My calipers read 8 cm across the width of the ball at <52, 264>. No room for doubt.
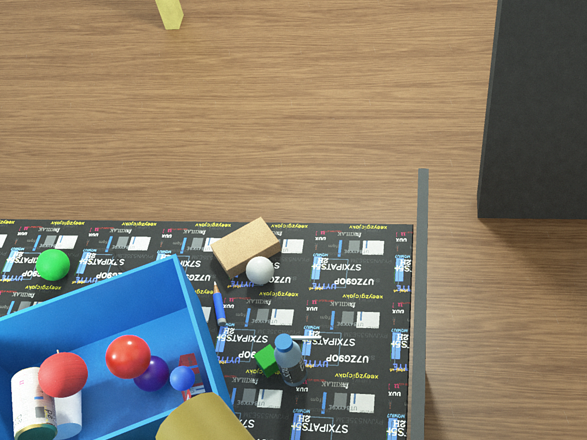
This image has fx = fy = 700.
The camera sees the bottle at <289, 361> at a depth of 150 cm.
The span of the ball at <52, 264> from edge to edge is 8 cm.
